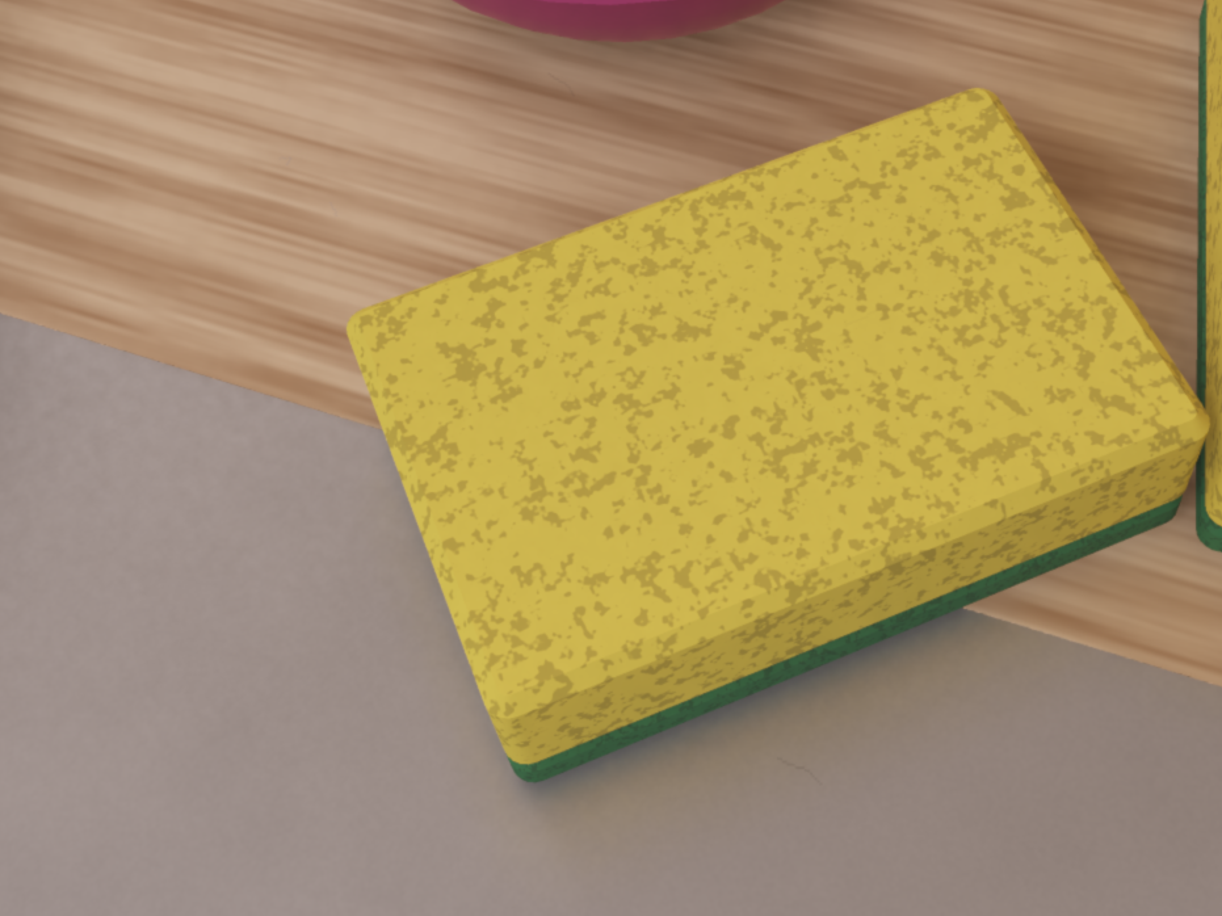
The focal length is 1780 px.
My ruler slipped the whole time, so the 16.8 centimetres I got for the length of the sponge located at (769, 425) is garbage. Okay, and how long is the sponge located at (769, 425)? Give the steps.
Distance ≈ 22.4 cm
Edge pixels: (430, 553), (1117, 278)
Apparent span = √((1117 − 430)² + (553 − 278)²) = 740 px
True span = distance × apparent span / focal length = 22.4 × 740 / 1780 = 9.3 cm
